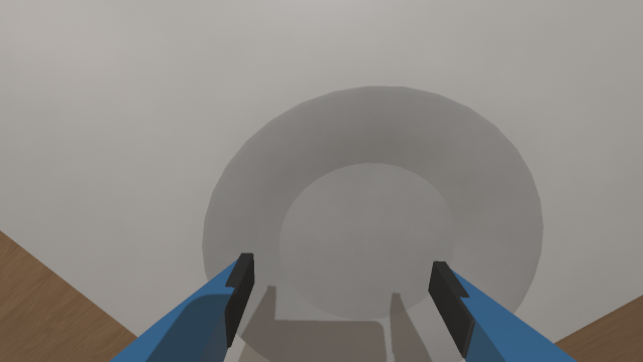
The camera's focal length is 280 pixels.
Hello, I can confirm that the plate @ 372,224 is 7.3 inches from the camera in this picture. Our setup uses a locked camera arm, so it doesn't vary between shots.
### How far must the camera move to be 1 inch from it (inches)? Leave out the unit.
6.3

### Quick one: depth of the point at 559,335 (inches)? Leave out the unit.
8.6

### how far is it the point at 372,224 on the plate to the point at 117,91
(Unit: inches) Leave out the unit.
6.8

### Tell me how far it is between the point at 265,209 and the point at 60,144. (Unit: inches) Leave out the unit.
5.2

